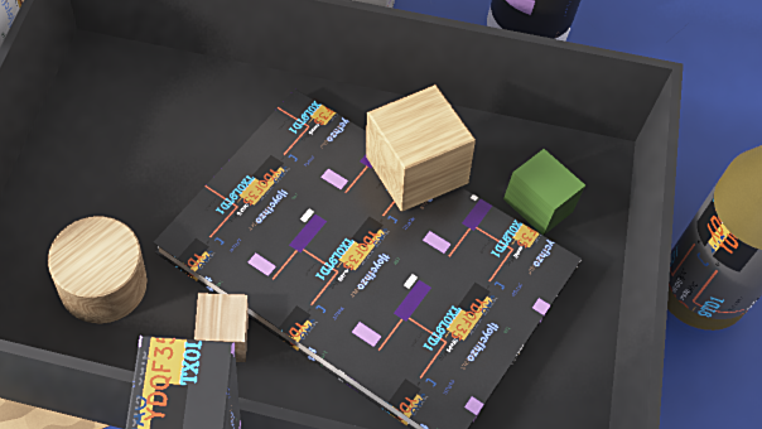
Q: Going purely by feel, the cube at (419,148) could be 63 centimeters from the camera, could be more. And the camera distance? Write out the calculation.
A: Real size ≈ 6.0 cm
Edge pixels: (373, 166), (465, 127)
Size in the image = √((465 − 373)² + (166 − 127)²) = 100 px
Focal length ≈ 1050 px
Depth = focal length × real size ÷ size in the image = 1050 × 6.0 ÷ 100 = 63.0 cm
